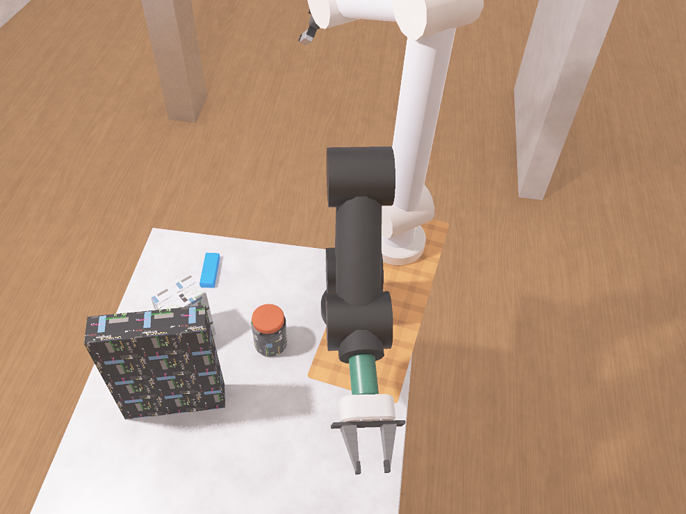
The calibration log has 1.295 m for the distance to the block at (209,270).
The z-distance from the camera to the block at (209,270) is 1.295 m.
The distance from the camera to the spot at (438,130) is 2.757 m.
